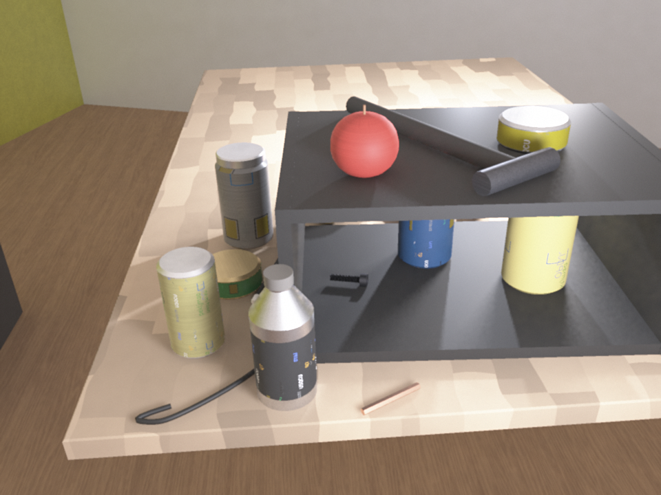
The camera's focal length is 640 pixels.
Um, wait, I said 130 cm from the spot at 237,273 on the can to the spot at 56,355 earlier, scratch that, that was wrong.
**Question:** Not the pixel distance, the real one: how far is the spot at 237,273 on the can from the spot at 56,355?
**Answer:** 161.4 cm

